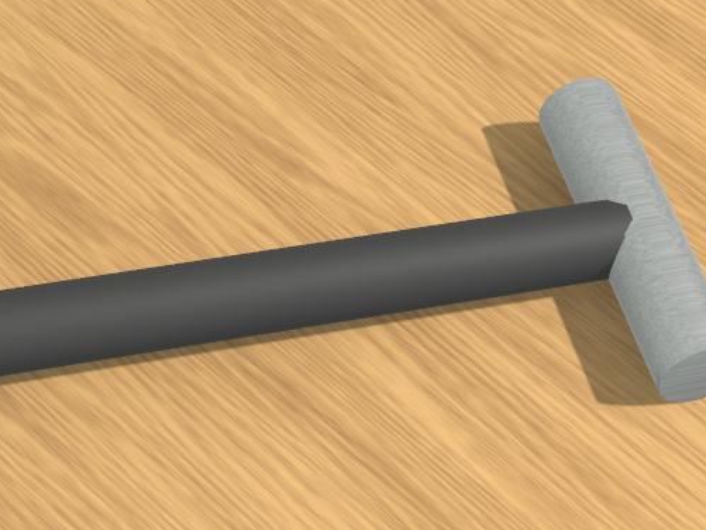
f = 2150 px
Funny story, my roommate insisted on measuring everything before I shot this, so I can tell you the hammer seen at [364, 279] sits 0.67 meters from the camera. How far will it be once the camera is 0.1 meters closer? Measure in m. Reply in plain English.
That comes to 0.57 meters.
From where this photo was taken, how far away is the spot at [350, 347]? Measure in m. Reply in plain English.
It's 0.683 meters away.
